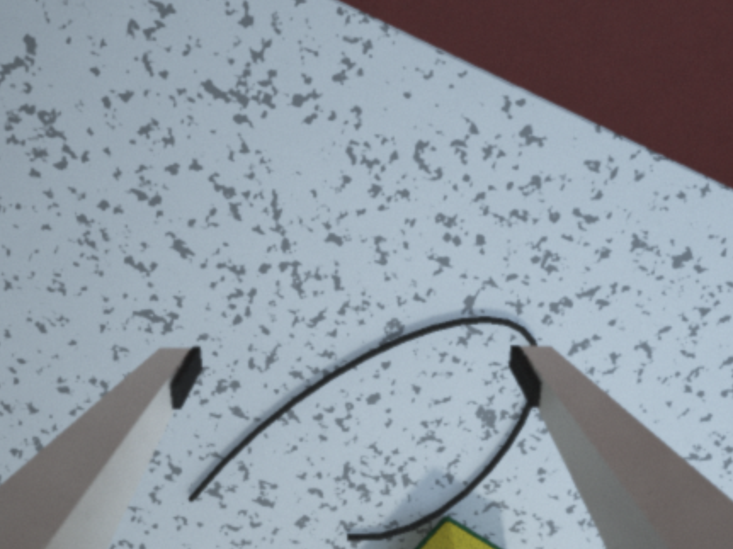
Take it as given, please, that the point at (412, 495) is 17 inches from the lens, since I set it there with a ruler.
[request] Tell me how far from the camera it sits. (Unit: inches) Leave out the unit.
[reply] 17
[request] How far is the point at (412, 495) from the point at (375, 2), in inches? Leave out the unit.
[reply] 40.5
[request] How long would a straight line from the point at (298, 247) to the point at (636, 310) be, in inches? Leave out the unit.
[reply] 9.5
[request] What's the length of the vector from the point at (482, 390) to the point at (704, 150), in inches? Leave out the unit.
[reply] 45.6
